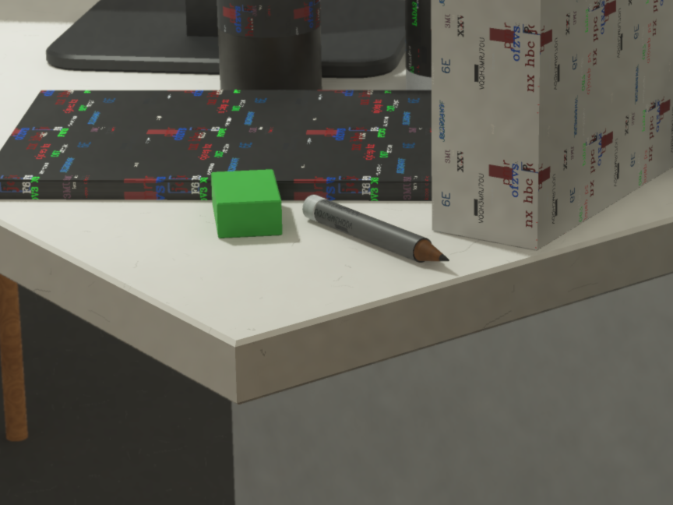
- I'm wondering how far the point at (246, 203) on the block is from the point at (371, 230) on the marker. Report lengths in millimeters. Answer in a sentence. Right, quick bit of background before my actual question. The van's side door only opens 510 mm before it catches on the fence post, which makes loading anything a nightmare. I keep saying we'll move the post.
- Measured point to point, the point at (371, 230) on the marker and the point at (246, 203) on the block are 63 mm apart.
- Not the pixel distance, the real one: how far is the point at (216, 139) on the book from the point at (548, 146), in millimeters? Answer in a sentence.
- The segment joining the point at (216, 139) on the book and the point at (548, 146) has a length of 225 mm.
